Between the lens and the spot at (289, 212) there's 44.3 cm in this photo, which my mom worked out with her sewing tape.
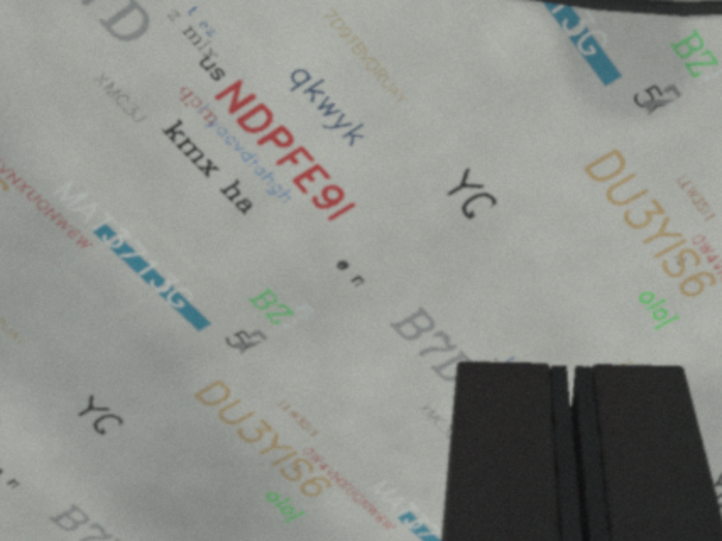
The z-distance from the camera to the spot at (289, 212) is 44.3 cm.
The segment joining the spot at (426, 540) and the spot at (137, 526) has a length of 11.1 cm.
